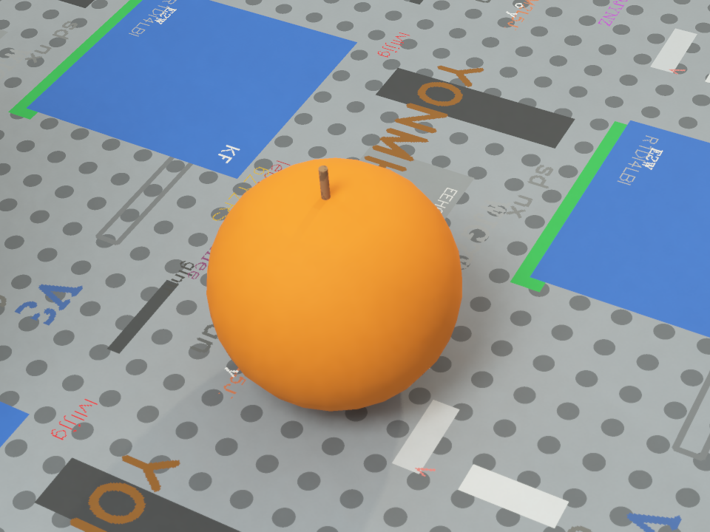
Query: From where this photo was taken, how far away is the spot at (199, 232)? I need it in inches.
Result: 19.2 inches or so.
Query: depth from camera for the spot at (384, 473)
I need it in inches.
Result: Looks like 16.3 inches.
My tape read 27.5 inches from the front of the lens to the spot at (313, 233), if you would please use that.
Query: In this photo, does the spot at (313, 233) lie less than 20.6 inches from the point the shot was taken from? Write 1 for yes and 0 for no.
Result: 0
